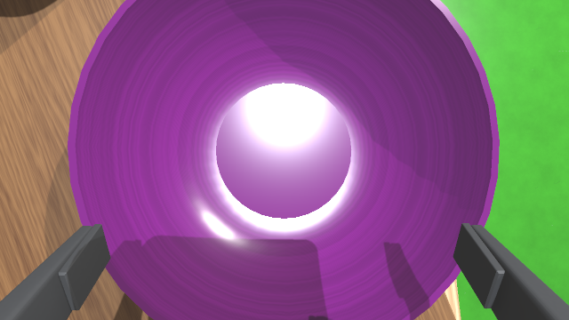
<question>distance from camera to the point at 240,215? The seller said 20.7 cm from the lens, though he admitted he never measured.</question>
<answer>Its depth is about 19.5 cm.</answer>
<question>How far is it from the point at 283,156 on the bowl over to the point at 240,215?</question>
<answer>approx 3.9 cm</answer>
